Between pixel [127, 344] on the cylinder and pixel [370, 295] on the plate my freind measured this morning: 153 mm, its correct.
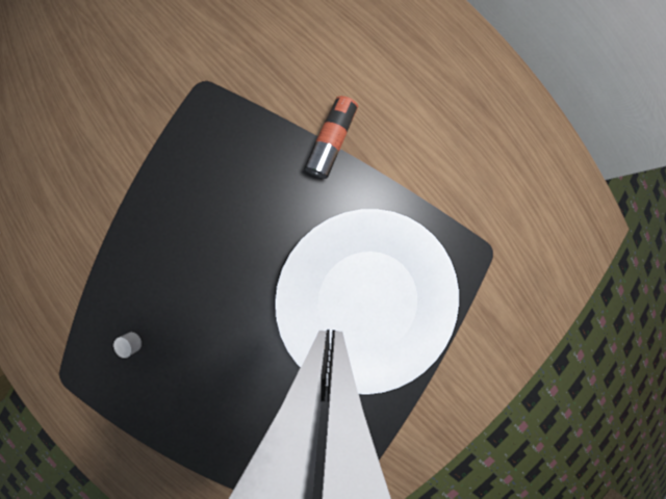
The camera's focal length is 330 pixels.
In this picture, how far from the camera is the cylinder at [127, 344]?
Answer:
Roughly 165 mm
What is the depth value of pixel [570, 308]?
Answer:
Roughly 217 mm
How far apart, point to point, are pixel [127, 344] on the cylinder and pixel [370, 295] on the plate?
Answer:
153 mm
